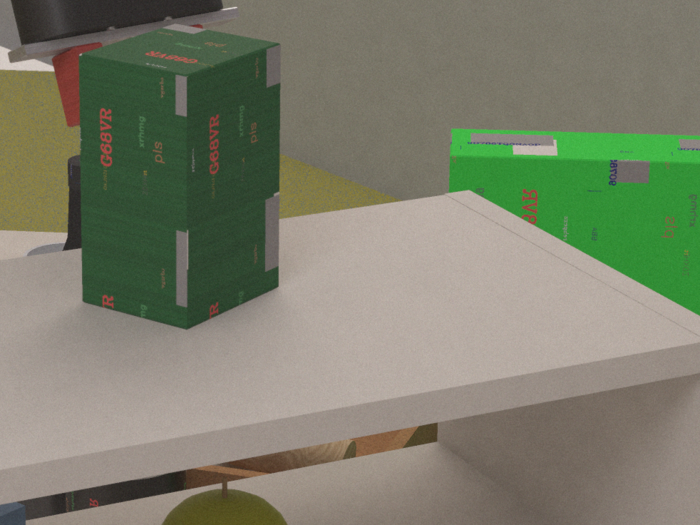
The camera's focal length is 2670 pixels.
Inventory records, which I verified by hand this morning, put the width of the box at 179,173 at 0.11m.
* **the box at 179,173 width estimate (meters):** 0.11
